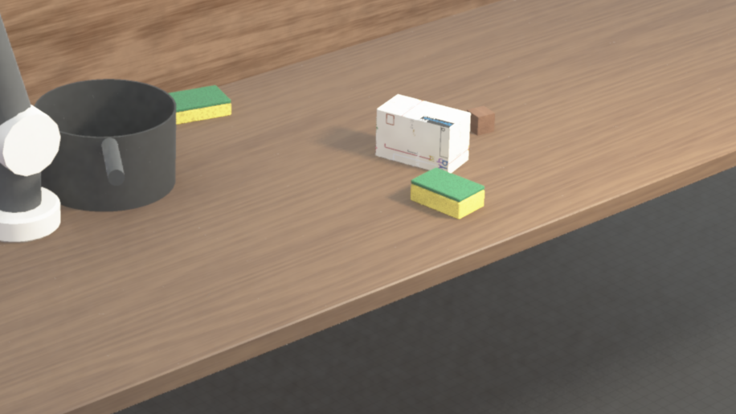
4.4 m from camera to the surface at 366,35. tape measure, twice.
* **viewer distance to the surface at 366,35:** 4.4 m
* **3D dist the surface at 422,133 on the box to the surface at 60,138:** 0.6 m
